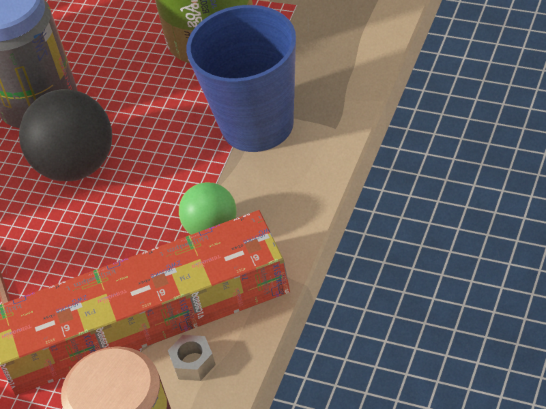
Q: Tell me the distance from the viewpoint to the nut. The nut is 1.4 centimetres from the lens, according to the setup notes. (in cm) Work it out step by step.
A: 1.4 centimetres can't be right, so I'll go by the picture.
True size ≈ 2.6 cm
Opposite edges: (172, 365), (210, 350)
Size in the image = √((210 - 172)² + (365 - 350)²) = 41 px
Focal length ≈ 1350 px
Depth = focal length · true size / size in the image = 1350 · 2.6 / 41 = 85.6 cm
